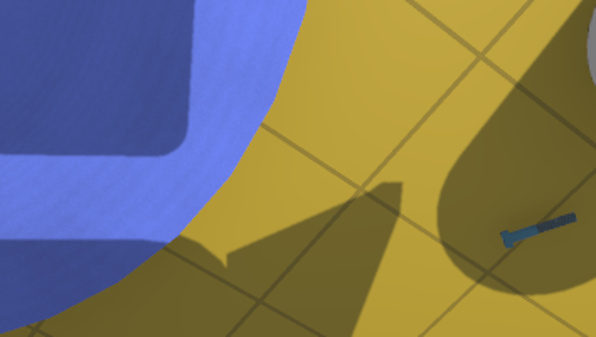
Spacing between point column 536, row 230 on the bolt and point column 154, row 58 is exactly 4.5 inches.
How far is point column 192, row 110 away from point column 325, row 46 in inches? 1.4 inches
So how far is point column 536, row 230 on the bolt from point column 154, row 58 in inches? 4.5 inches
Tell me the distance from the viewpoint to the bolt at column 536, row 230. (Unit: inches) 7.4 inches
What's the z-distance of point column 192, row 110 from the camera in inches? 6.3 inches
